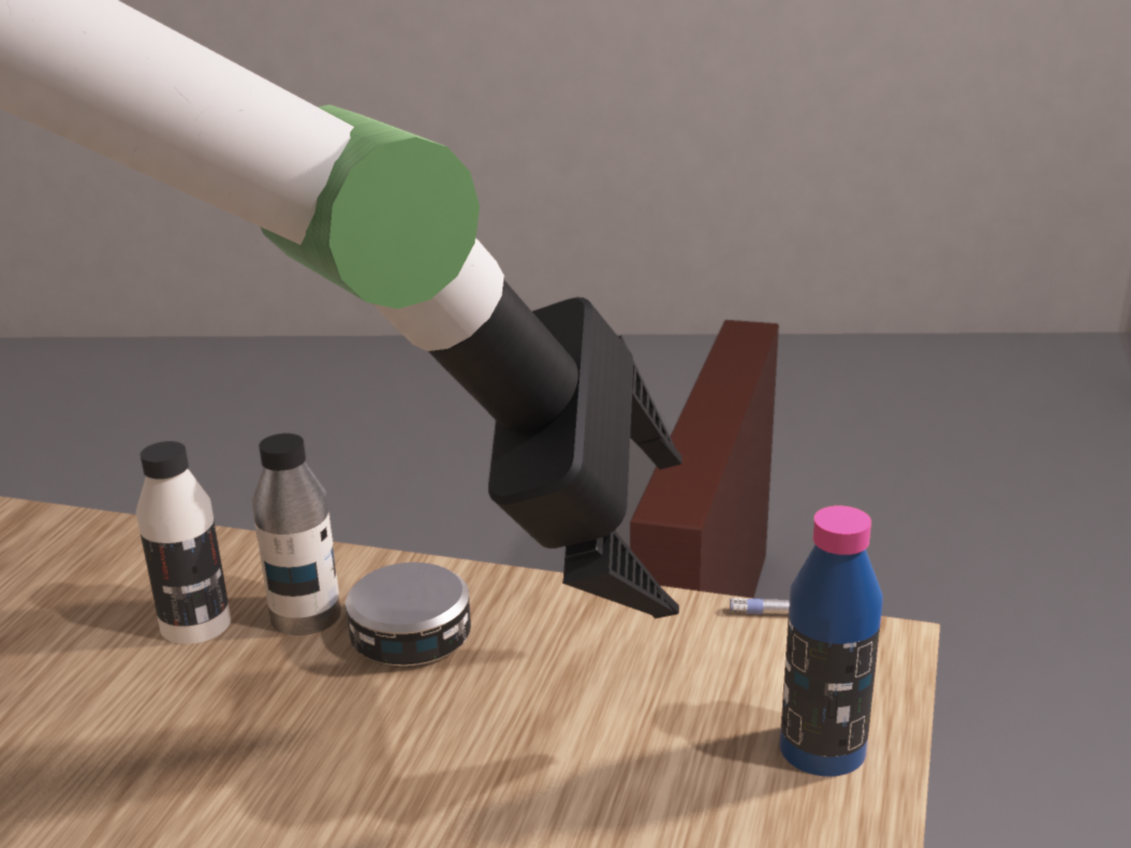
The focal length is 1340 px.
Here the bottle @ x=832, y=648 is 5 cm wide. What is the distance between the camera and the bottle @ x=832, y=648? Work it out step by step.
Physical size ≈ 5.0 cm (as stated)
Endpoints: (787, 638), (878, 645)
Size in pixels = √((878 - 787)² + (645 - 638)²) = 91 px
Distance = focal length × physical size / size in pixels = 1340 × 5.0 / 91 = 73.6 cm
